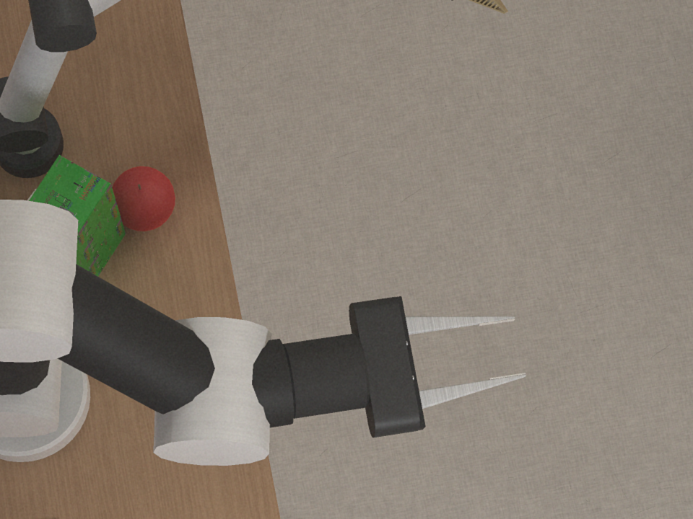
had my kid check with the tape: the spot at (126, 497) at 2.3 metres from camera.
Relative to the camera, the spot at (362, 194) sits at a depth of 3.4 metres.
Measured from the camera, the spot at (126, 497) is 2.3 metres away.
